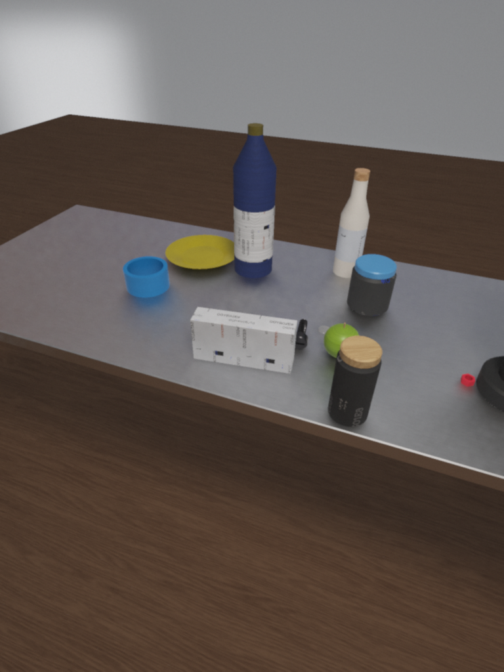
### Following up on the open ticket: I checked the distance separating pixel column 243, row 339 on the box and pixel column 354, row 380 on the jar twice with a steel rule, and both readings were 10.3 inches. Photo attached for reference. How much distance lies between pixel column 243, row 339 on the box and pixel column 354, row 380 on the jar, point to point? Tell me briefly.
10.3 inches

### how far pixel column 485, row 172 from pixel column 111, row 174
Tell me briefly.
I get 176.7 inches.

